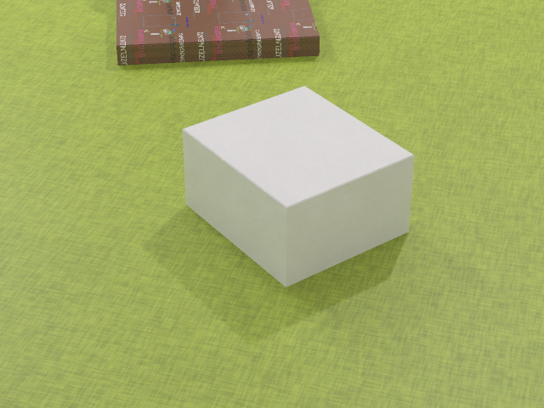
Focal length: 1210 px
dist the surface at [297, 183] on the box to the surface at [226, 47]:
32.1 cm
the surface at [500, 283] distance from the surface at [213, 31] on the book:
41.4 cm
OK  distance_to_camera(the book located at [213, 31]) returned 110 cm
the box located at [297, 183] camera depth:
80.3 cm
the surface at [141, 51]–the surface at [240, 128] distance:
25.2 cm
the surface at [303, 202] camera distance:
78.6 cm
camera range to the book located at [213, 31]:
110 cm
